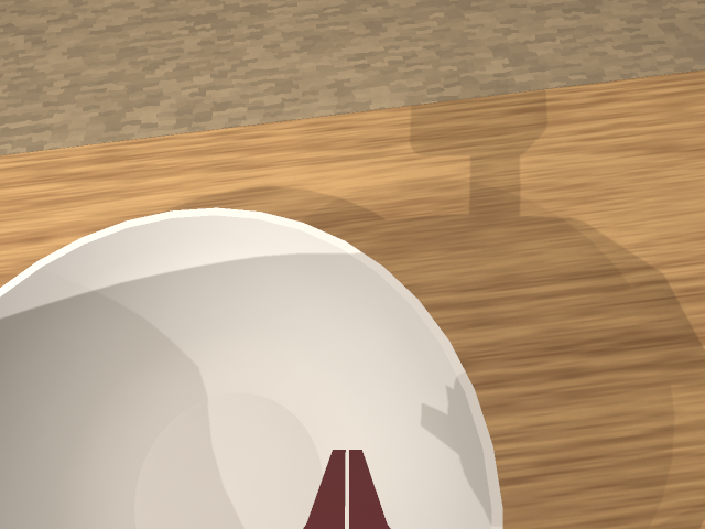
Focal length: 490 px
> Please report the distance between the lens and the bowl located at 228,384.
About 20.7 cm.
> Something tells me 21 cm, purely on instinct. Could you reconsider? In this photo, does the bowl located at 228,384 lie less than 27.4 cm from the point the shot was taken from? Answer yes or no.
Yes.
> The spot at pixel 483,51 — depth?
About 126.1 cm.
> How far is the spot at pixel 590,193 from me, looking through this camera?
About 24.2 cm.
